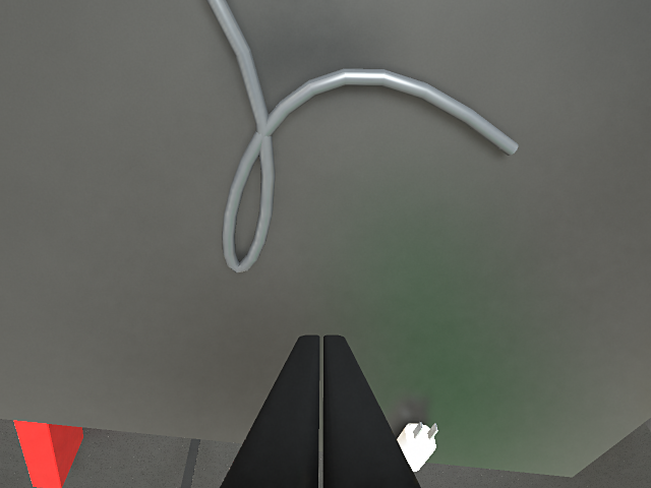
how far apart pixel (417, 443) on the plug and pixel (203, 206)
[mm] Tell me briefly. 255mm or so.
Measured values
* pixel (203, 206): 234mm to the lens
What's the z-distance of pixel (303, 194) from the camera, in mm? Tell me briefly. 231mm from the camera.
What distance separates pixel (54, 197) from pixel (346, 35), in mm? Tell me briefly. 171mm
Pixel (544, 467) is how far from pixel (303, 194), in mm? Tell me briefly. 399mm
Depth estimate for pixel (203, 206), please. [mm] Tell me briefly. No need to estimate: it's 234mm.
